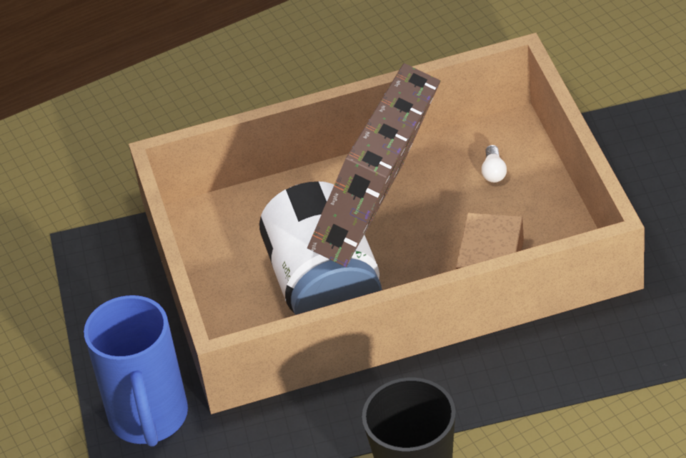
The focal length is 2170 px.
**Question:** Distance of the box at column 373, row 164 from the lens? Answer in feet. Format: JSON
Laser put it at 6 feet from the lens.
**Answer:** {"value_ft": 6}

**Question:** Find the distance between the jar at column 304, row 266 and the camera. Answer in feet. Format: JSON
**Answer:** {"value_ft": 6}

